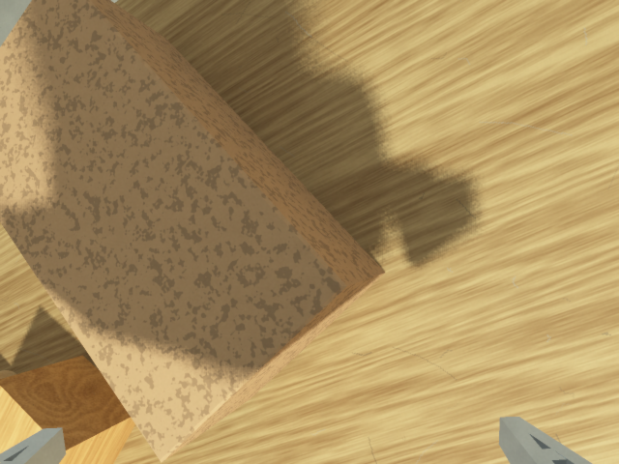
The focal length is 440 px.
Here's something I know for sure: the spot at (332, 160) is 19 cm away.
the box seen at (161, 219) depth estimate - 14.1 cm
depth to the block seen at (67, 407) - 19.6 cm
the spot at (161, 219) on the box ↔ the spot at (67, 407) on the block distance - 11.6 cm
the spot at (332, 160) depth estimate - 19 cm
